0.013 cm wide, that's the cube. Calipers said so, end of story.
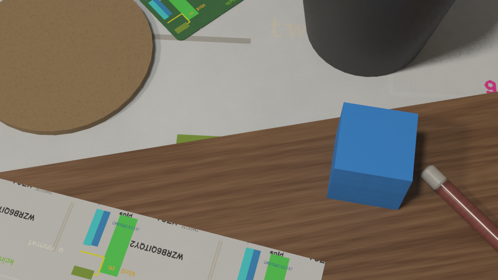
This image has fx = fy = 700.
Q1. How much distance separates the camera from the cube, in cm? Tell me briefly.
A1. 29.5 cm from the camera.

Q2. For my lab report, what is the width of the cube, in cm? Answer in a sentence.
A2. Roughly 3.4 cm. The 0.013 cm figure must have the wrong number or unit.

